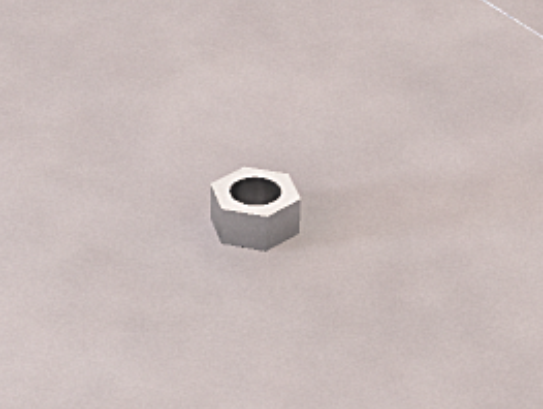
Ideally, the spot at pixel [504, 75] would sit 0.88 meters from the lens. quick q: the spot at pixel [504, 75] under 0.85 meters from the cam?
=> Yes
